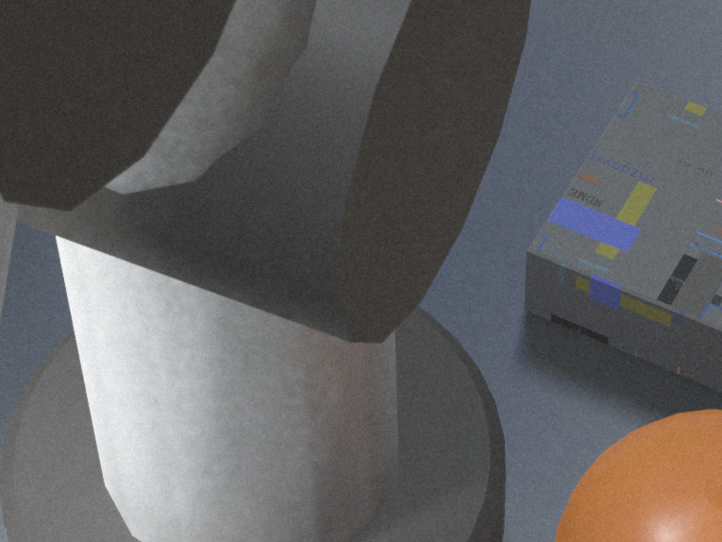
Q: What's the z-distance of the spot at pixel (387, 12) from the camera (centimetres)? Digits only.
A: 46.6
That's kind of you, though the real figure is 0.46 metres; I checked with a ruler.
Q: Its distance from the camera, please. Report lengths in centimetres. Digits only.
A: 46
